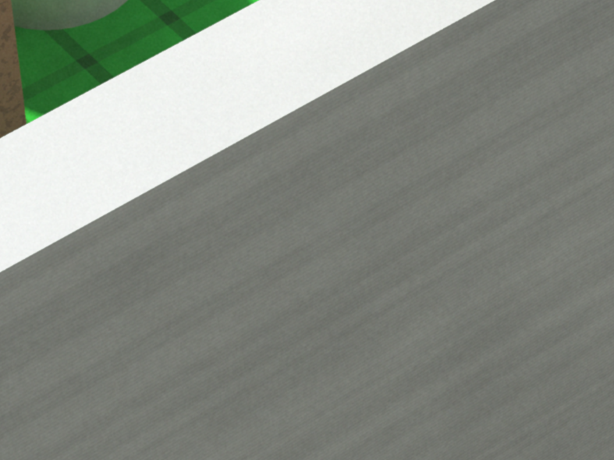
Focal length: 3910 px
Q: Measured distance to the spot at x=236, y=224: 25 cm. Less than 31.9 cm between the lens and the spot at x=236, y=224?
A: Yes
